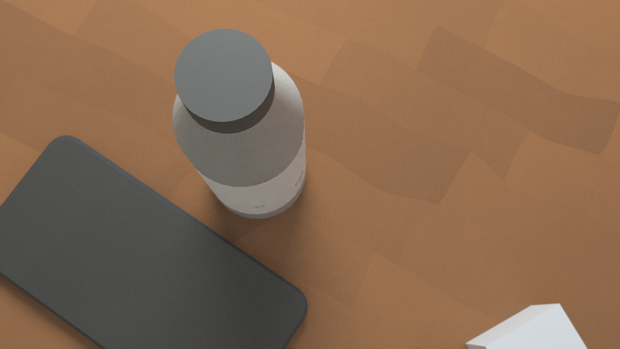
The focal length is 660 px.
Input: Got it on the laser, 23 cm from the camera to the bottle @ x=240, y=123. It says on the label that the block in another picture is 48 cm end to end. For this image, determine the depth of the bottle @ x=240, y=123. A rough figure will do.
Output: The bottle @ x=240, y=123 is at a depth of 23 cm.
